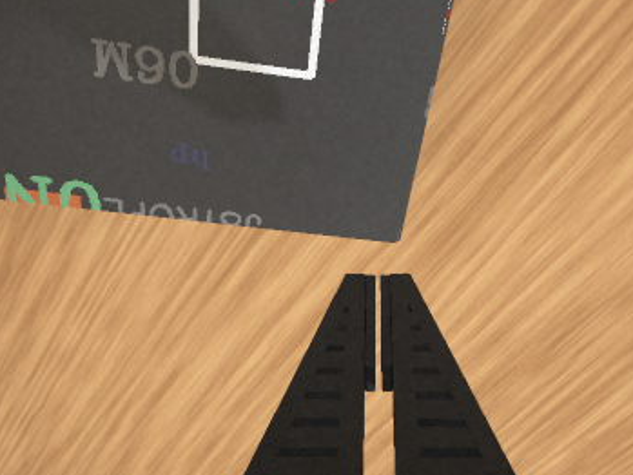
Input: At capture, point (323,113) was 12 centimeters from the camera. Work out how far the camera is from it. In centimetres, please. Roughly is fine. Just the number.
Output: 12
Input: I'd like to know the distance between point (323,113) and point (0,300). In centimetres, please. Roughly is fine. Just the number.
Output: 12
